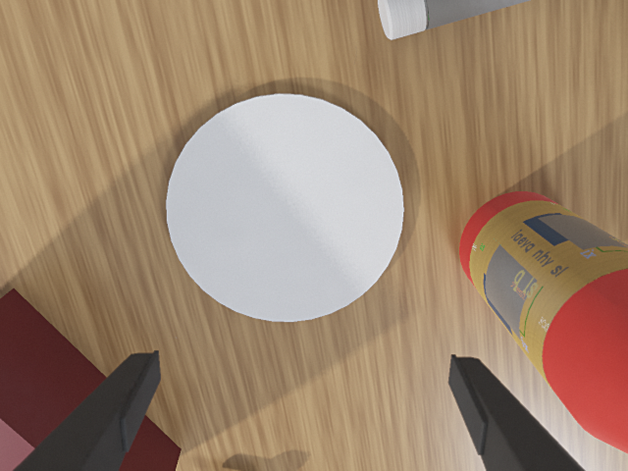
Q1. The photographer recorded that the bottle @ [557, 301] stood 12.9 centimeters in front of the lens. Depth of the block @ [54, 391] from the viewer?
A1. The block @ [54, 391] sits 18.1 centimeters from the camera.

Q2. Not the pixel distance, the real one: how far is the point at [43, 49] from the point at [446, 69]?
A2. The straight-line distance between the point at [43, 49] and the point at [446, 69] is 12.6 centimeters.

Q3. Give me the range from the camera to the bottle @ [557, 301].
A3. Relative to the camera, the bottle @ [557, 301] sits at a depth of 12.9 centimeters.

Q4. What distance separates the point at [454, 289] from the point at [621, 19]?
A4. Measured point to point, the point at [454, 289] and the point at [621, 19] are 10.2 centimeters apart.

